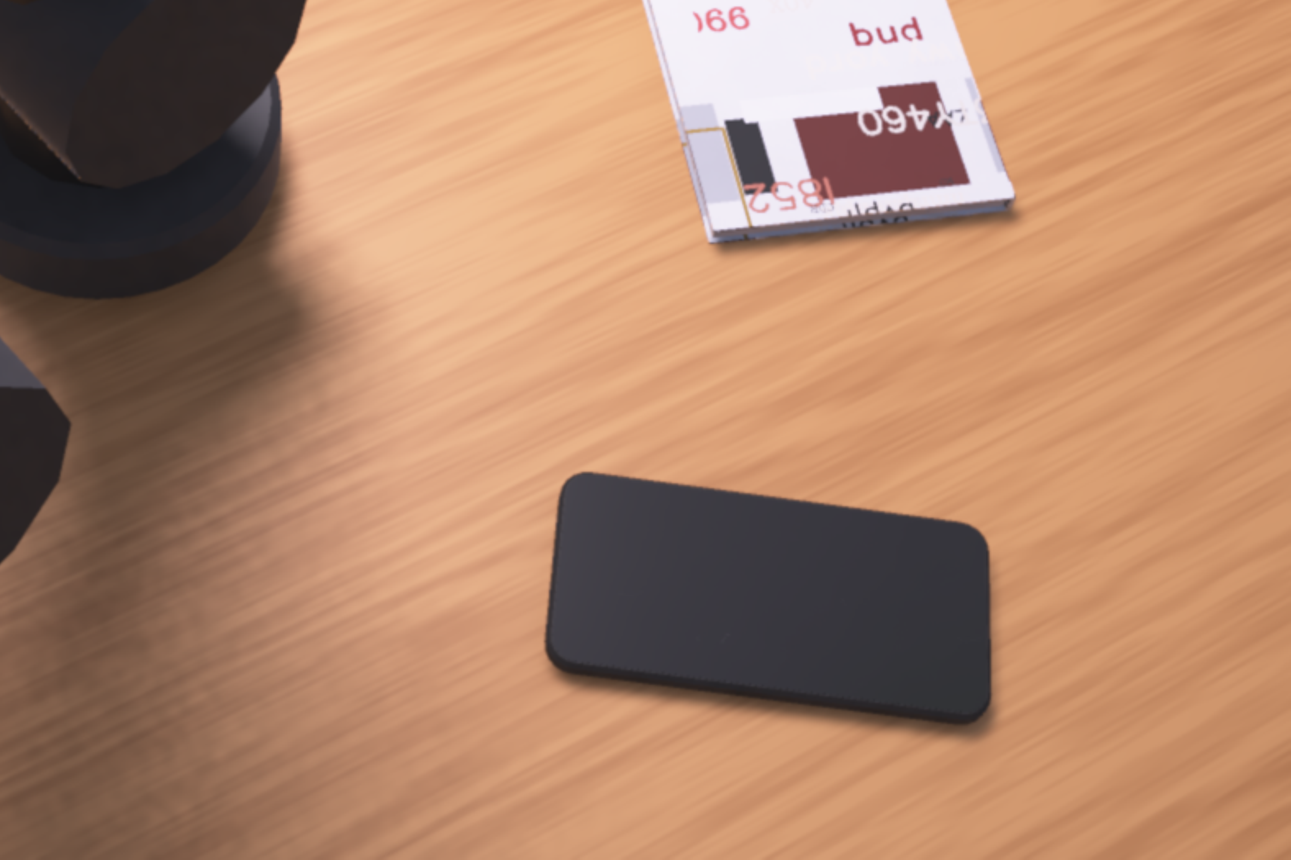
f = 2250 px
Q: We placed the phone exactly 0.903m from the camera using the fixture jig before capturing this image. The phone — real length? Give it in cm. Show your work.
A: Depth = 90.3 cm (from the question)
Edge pixels: (550, 568), (990, 627)
Apparent size = √((990 − 550)² + (627 − 568)²) = 444 px
Physical size = depth × apparent size / focal length = 90.3 × 444 / 2250 = 17.8 cm
